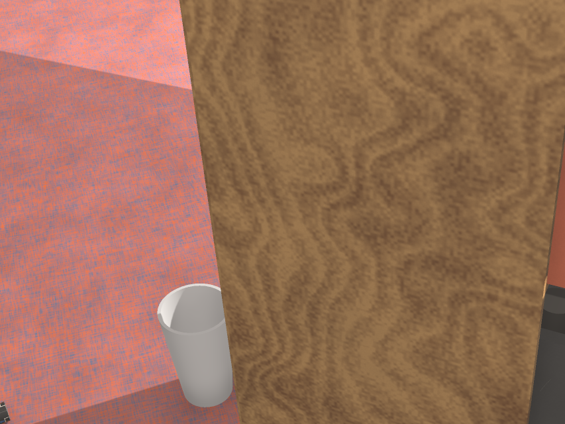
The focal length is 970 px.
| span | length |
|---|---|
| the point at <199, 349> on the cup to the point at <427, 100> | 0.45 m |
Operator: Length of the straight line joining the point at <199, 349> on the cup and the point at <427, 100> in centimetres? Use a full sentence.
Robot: The segment joining the point at <199, 349> on the cup and the point at <427, 100> has a length of 45 cm.
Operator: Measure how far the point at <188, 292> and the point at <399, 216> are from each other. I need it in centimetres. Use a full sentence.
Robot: Measured point to point, the point at <188, 292> and the point at <399, 216> are 41.6 cm apart.
